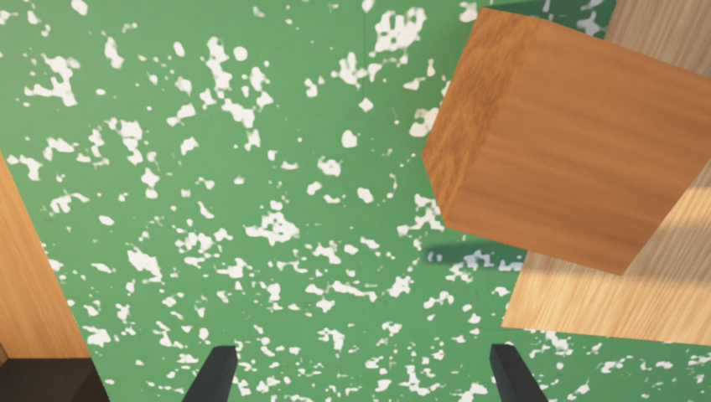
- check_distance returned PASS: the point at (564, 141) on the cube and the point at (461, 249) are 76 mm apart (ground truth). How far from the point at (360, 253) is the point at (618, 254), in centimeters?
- 8.4 cm
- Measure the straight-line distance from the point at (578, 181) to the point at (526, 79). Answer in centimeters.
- 2.7 cm
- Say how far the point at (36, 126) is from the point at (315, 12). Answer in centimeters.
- 9.9 cm
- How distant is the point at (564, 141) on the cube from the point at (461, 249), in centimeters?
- 7.6 cm
